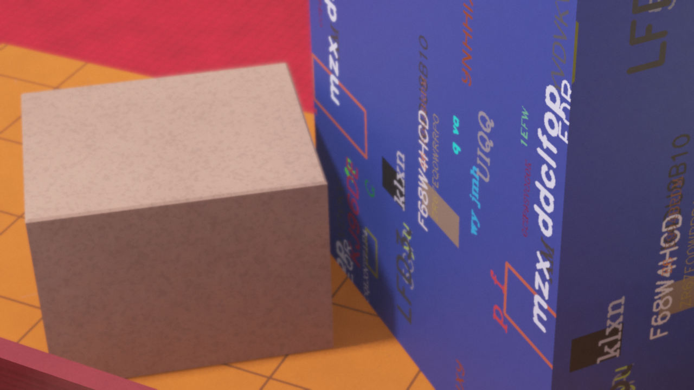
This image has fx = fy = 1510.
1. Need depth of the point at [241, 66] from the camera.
2.246 meters
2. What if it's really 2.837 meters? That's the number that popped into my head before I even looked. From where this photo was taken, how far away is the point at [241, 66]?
2.246 meters
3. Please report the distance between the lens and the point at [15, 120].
0.636 meters
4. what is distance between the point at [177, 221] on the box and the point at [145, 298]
0.031 meters
